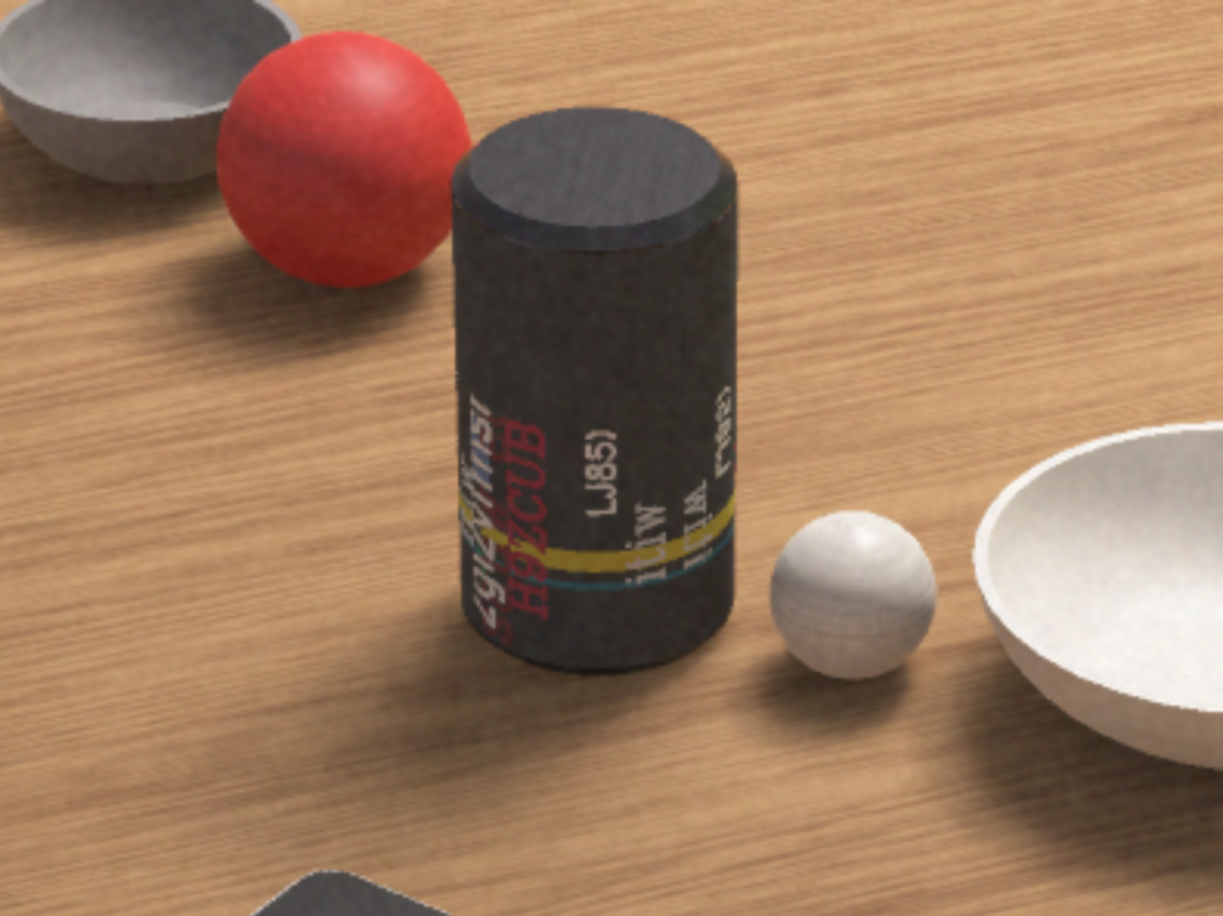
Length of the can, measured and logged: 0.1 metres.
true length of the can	0.1 metres
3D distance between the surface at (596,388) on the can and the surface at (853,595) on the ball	0.06 metres
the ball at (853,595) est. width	0.03 metres
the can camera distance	0.97 metres
